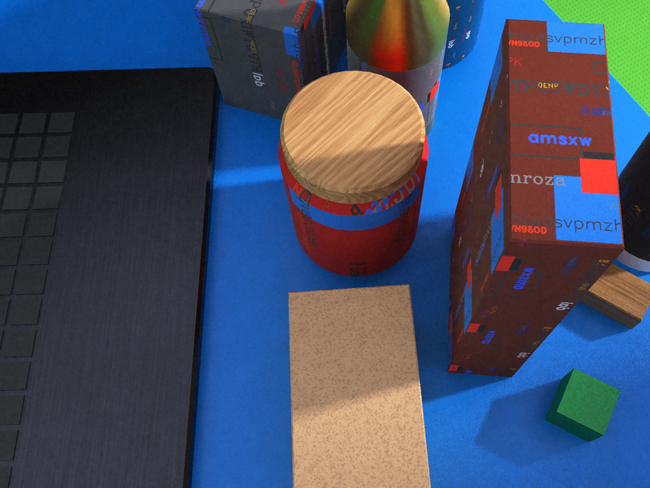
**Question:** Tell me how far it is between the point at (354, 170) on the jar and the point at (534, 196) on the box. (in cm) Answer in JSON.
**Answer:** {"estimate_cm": 11.5}

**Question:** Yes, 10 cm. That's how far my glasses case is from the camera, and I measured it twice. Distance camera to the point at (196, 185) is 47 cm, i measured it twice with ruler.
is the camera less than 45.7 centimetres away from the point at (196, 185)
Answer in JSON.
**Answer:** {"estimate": false}

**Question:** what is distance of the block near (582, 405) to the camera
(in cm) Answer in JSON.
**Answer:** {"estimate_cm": 37.6}

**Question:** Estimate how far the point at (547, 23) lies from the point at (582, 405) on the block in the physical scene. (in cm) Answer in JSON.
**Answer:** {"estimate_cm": 22.1}

